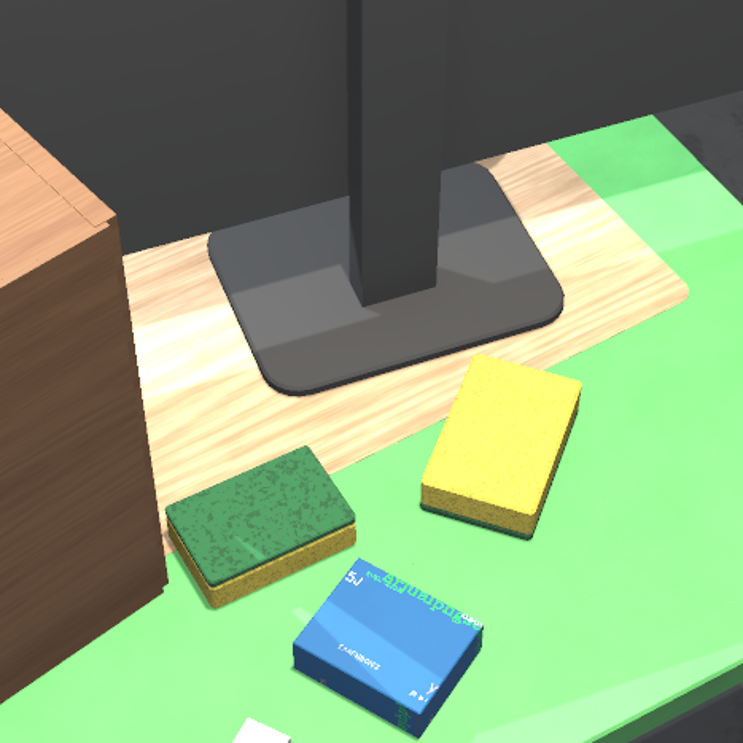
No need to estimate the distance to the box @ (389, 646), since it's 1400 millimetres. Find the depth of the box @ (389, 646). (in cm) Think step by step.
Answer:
Distance from the camera = 140.0 cm (from the question)
So the depth is 140.0 cm.
